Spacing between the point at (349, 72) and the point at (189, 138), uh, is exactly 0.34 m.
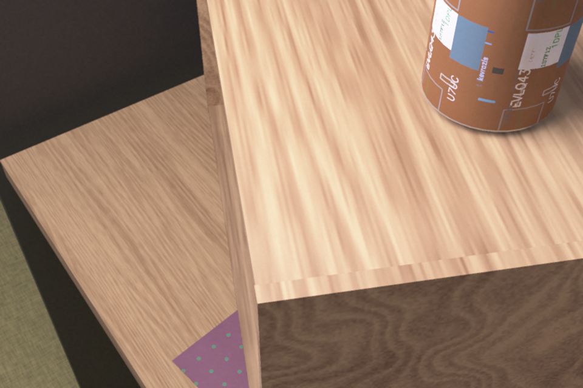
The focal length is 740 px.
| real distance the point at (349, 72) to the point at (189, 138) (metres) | 0.34 |
